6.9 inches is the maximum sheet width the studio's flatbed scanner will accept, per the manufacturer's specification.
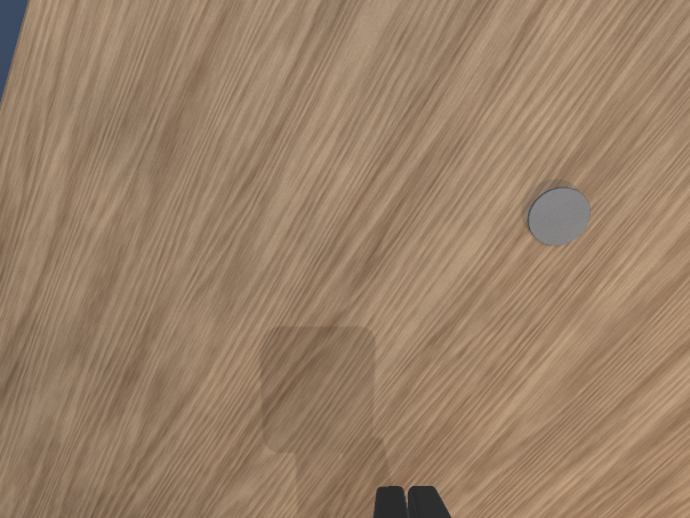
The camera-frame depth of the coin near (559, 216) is 7.5 inches.
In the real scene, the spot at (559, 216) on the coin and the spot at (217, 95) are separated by 5.5 inches, point to point.
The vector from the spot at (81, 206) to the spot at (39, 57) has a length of 2.3 inches.
